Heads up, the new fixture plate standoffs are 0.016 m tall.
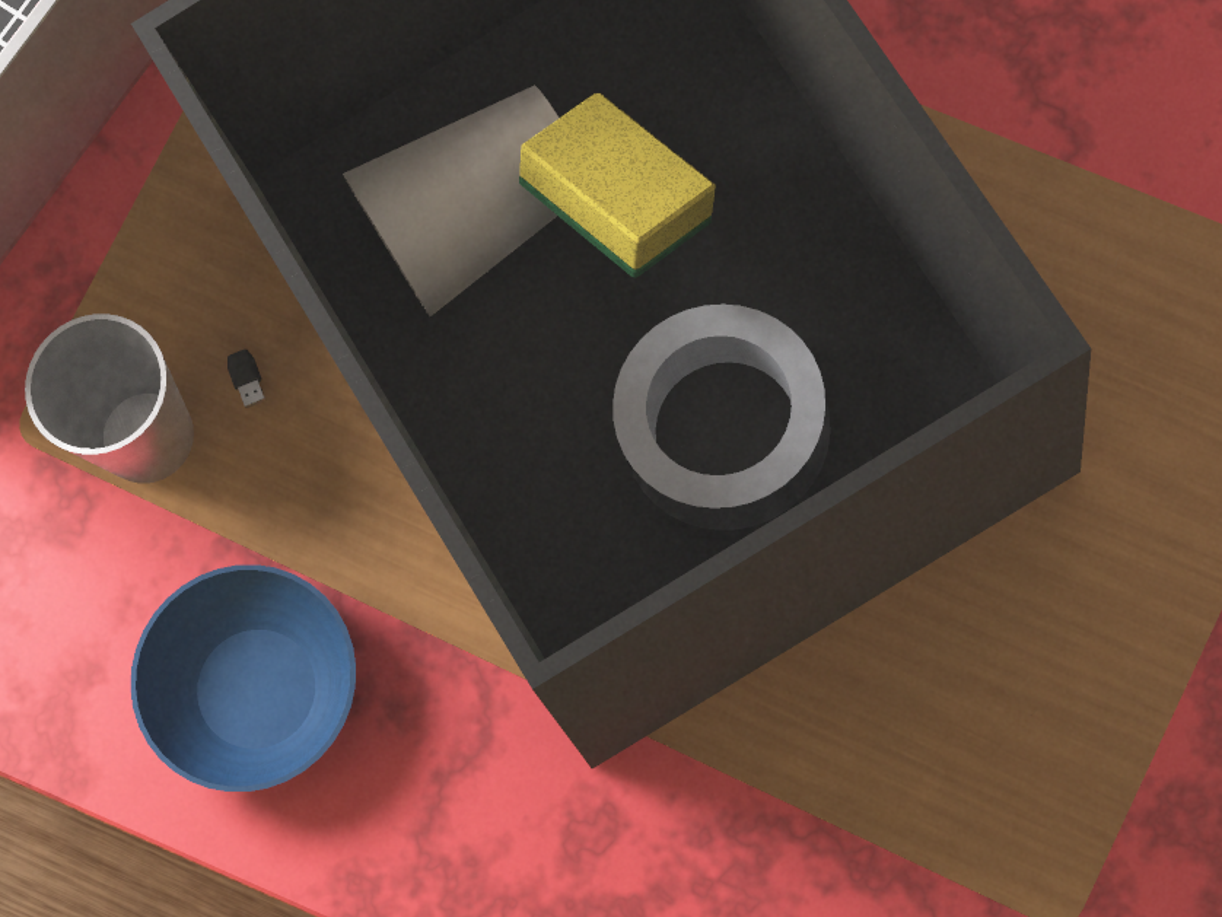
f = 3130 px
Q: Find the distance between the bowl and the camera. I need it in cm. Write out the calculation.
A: True size ≈ 12.1 cm
Opposite edges: (131, 677), (355, 677)
Size in the image = 355 − 131 = 224 px
Depth = focal length × true size / size in the image = 3130 × 12.1 / 224 = 169.1 cm
